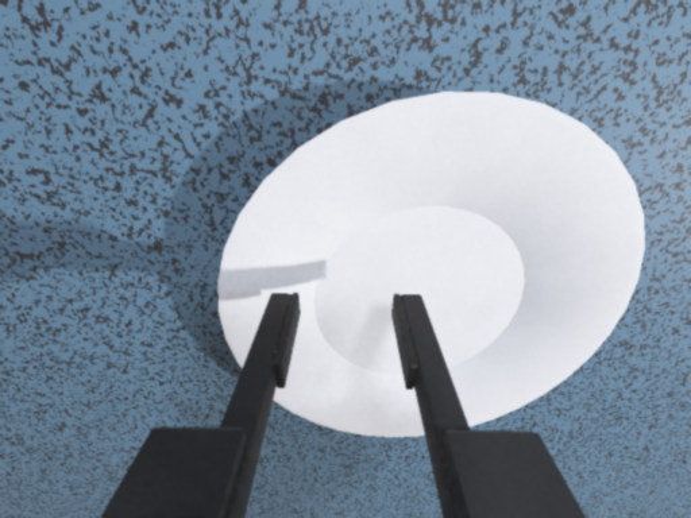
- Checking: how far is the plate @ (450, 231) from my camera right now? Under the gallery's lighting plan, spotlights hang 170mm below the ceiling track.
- 105mm
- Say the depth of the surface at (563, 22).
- 79mm
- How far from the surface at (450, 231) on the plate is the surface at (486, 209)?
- 14mm
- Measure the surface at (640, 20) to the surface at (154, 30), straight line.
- 135mm
